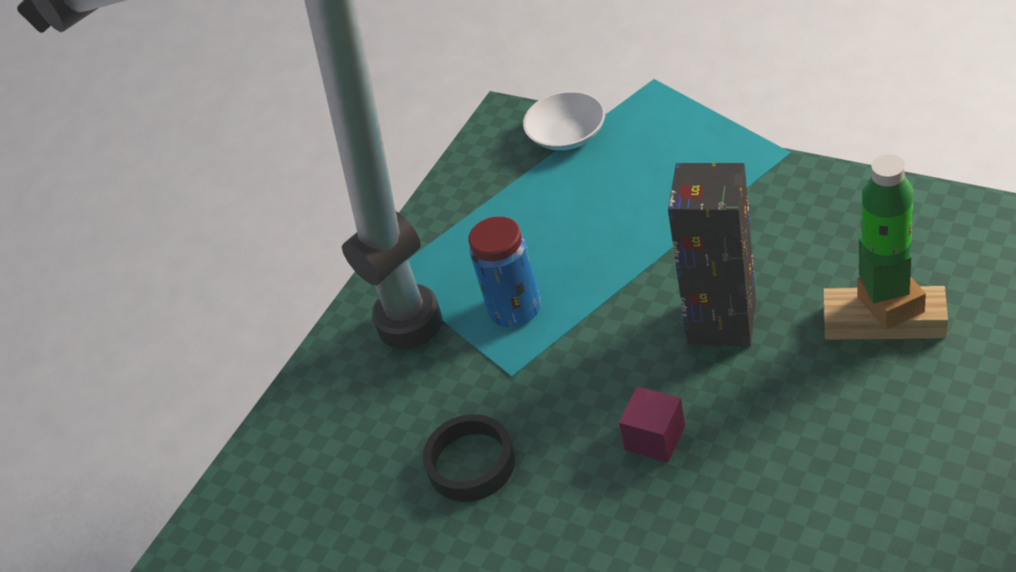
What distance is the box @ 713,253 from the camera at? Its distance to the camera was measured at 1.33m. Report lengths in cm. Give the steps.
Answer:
Distance from the camera = 133.0 cm (from the question)
So the depth is 133.0 cm.
